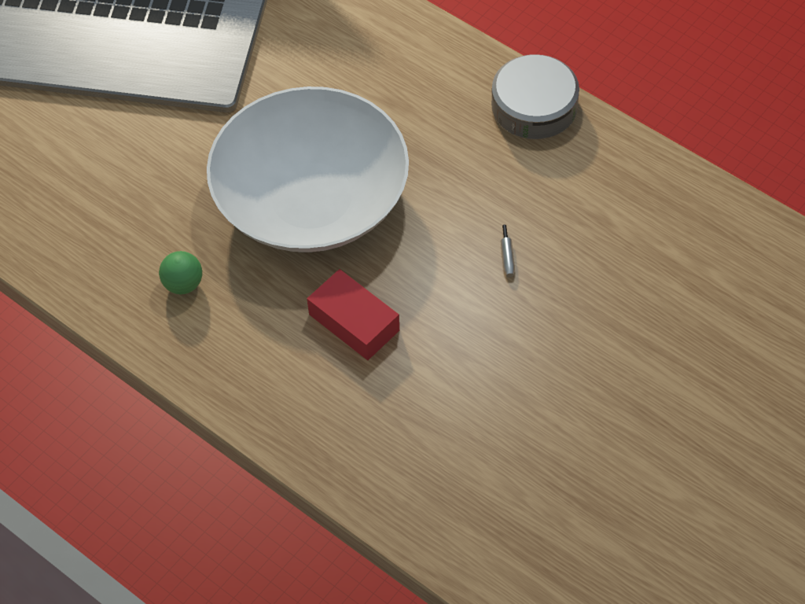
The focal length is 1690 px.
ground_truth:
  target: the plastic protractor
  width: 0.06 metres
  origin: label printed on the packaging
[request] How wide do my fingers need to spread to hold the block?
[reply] 0.05 metres.
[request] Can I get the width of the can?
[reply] 0.08 metres.
